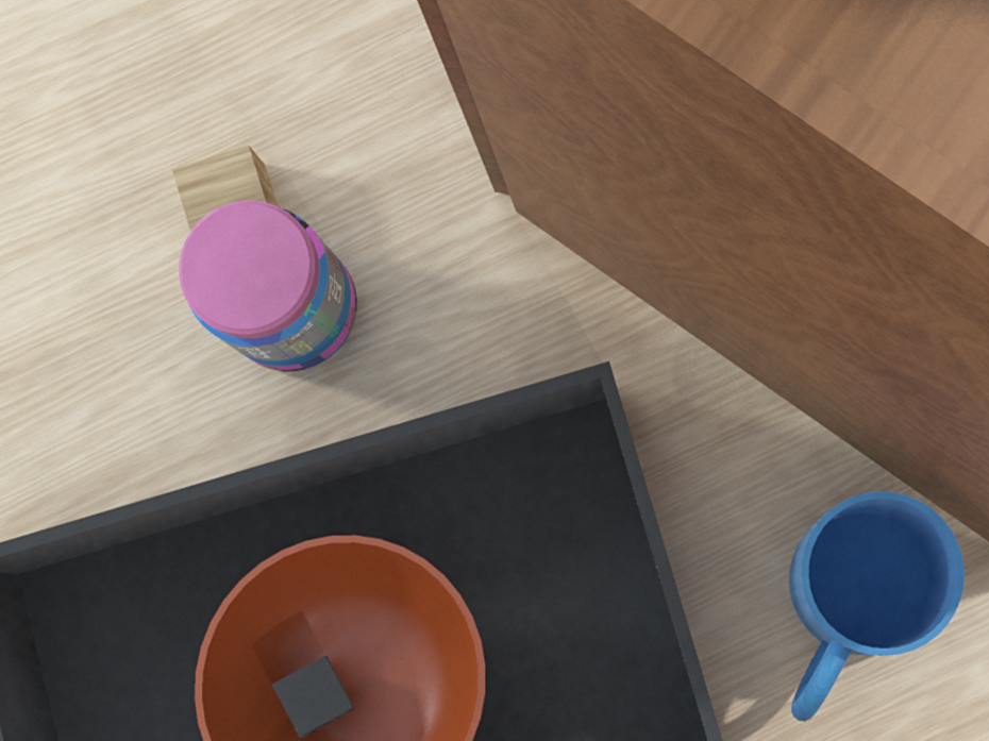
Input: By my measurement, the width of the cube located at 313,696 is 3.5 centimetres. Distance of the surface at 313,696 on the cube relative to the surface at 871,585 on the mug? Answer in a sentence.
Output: I get 35.1 centimetres.
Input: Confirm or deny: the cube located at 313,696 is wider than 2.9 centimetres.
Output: Yes
